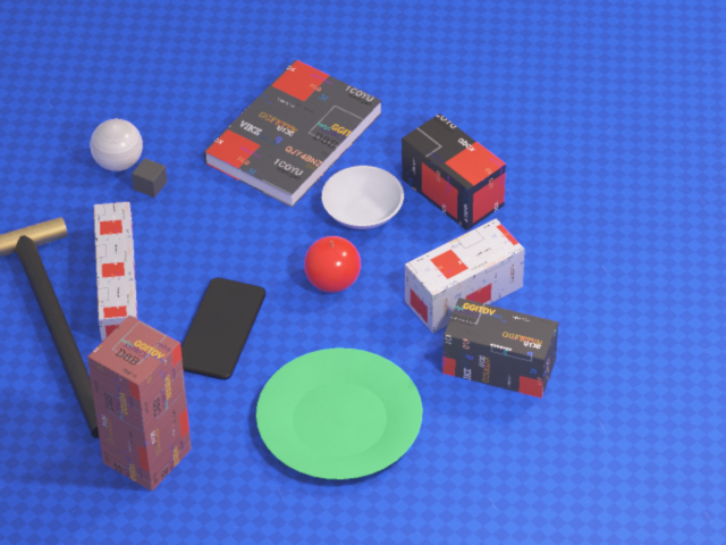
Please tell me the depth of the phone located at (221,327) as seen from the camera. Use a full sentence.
The depth of the phone located at (221,327) is 3.08 metres.

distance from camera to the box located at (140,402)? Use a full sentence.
The box located at (140,402) has a depth from the camera of 2.8 metres.

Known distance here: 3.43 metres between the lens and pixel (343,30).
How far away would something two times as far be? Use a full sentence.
Going by the figure you gave, it's 6.86 metres.

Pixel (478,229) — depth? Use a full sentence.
The range from the camera to pixel (478,229) is 3.09 metres.

